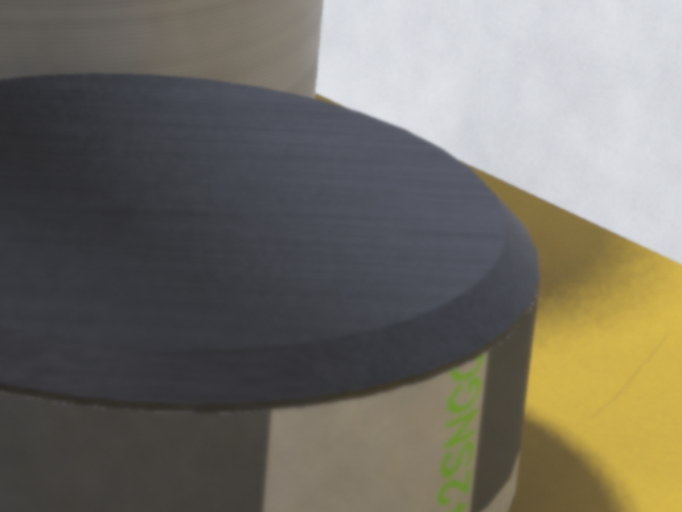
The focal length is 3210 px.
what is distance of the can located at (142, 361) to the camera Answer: 12.3 inches
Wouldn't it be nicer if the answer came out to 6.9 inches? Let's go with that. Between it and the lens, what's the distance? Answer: 12.3 inches
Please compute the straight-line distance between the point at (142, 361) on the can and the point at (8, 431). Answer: 0.6 inches
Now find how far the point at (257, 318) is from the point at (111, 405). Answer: 0.8 inches
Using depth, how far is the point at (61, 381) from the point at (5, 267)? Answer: 0.8 inches
